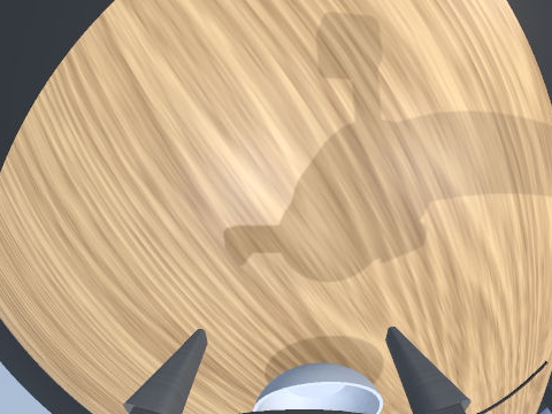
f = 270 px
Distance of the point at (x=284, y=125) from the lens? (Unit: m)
0.142 m.

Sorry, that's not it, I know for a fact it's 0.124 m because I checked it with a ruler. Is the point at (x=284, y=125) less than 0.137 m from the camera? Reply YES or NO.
YES.

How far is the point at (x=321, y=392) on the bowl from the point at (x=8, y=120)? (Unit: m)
1.417 m.

